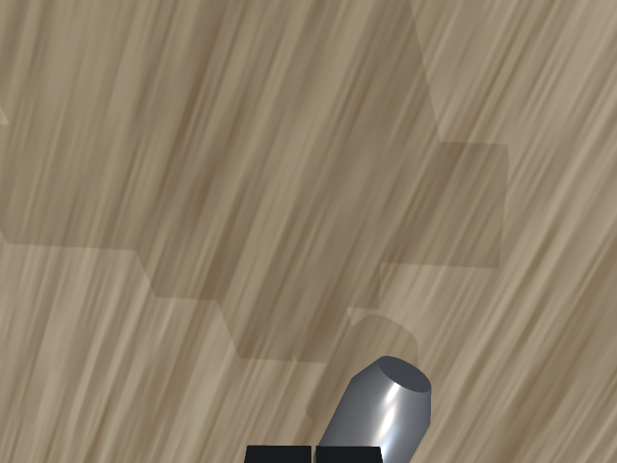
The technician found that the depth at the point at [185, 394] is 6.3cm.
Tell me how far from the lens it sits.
6.3cm.

